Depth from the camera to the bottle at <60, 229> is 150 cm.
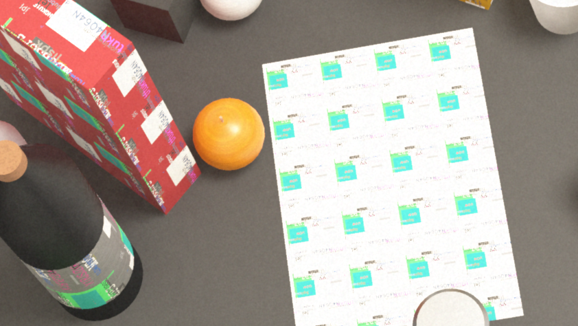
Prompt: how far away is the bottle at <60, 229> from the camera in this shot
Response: 150 cm

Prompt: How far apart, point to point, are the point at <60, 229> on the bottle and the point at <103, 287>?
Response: roughly 15 cm

